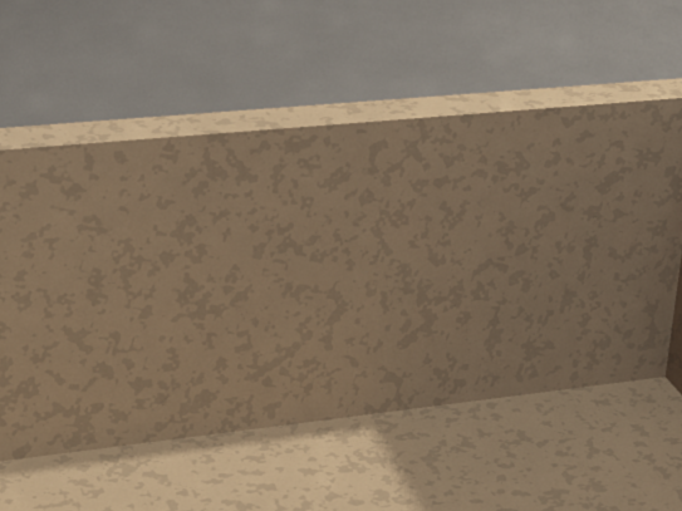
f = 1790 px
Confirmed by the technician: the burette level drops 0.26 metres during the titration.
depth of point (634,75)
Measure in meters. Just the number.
0.625

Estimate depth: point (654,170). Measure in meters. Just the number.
0.402

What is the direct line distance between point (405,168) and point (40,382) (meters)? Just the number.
0.09

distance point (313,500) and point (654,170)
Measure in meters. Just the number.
0.107

